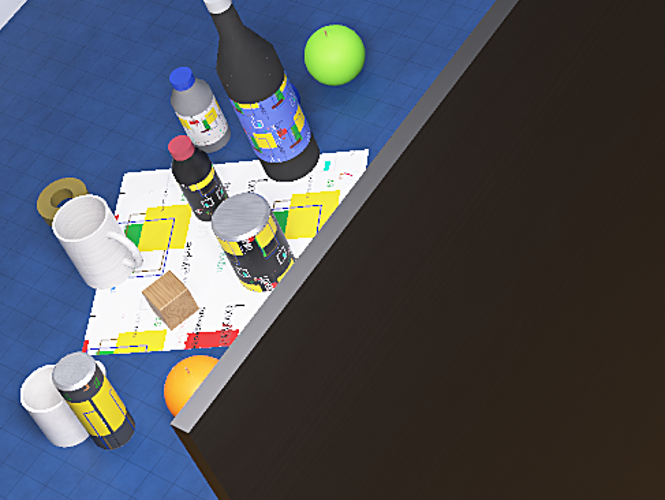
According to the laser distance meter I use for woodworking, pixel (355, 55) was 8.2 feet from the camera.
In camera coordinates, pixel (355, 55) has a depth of 8.2 feet.
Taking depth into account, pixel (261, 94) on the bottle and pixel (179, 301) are 0.9 feet apart.
